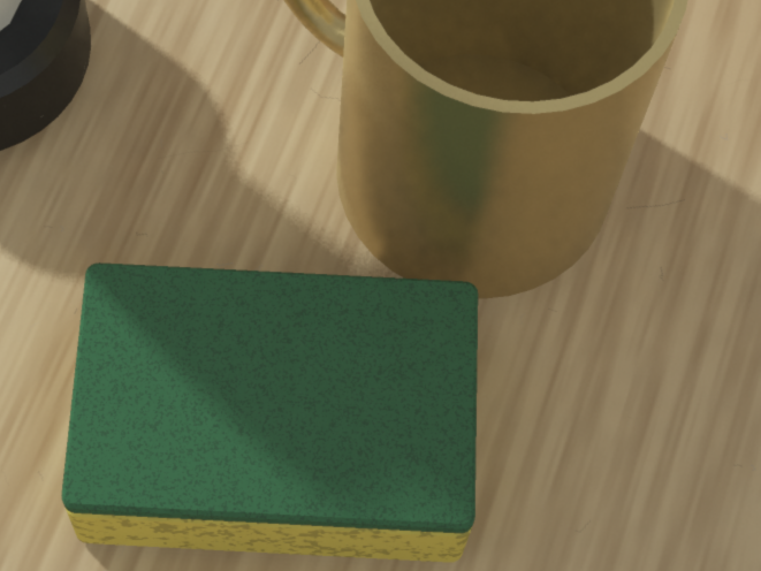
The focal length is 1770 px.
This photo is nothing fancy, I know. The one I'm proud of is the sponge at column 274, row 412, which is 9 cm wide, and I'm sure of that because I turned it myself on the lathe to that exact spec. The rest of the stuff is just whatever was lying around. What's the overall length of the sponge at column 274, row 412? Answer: 13 cm
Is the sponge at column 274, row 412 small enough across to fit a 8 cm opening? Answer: no
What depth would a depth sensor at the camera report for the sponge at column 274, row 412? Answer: 55 cm
